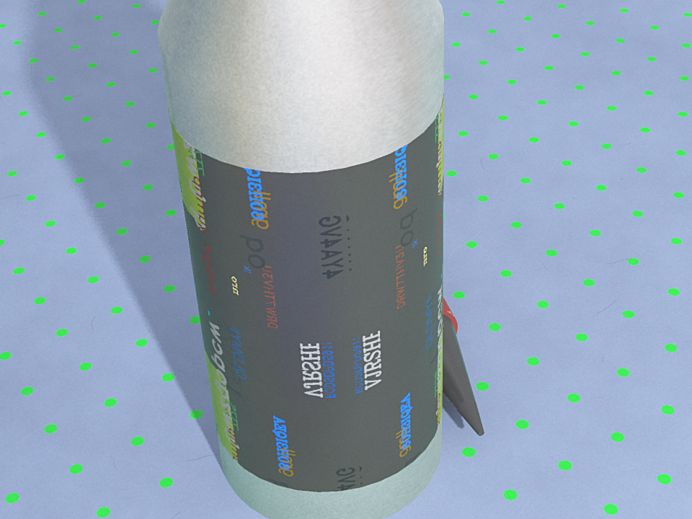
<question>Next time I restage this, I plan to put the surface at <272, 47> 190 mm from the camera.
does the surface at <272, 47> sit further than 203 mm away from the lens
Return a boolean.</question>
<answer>true</answer>
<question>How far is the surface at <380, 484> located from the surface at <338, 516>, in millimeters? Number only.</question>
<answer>14</answer>
